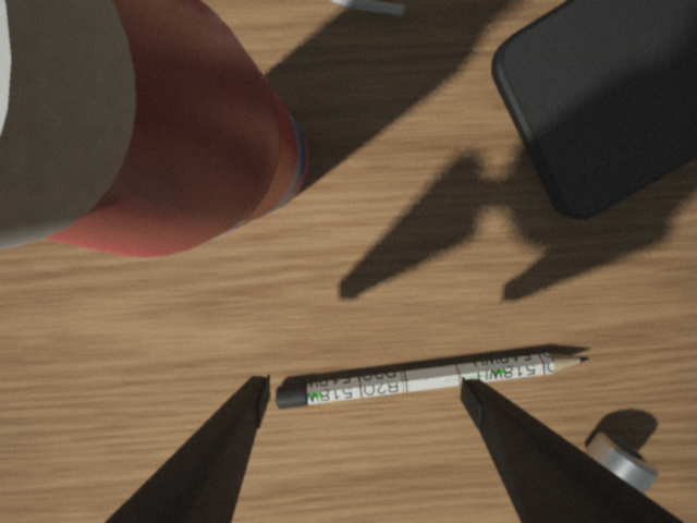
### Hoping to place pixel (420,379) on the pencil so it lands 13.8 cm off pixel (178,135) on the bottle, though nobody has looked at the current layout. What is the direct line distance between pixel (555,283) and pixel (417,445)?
Going straight from pixel (555,283) to pixel (417,445) covers 9.8 cm.

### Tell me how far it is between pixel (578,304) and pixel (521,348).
The vector from pixel (578,304) to pixel (521,348) has a length of 3.1 cm.

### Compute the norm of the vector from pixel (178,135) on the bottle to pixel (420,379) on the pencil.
The 3D distance between pixel (178,135) on the bottle and pixel (420,379) on the pencil comes to 14.5 cm.

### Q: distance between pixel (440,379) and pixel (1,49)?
The Euclidean distance from pixel (440,379) to pixel (1,49) measures 16.5 cm.

